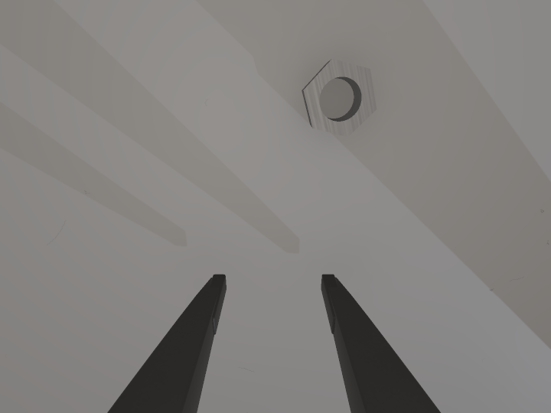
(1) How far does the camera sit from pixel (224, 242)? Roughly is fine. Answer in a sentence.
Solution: Its depth is about 15 centimetres.
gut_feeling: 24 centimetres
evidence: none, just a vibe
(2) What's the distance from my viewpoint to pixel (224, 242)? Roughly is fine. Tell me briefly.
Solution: 15 centimetres, roughly.
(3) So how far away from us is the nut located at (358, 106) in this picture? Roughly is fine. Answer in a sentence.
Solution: It's roughly 11 centimetres from the lens.
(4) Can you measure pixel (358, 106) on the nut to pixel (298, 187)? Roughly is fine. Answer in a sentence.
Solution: The distance is about 5 centimetres.
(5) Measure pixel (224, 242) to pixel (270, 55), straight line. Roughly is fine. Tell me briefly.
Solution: Estimated: 9 centimetres.
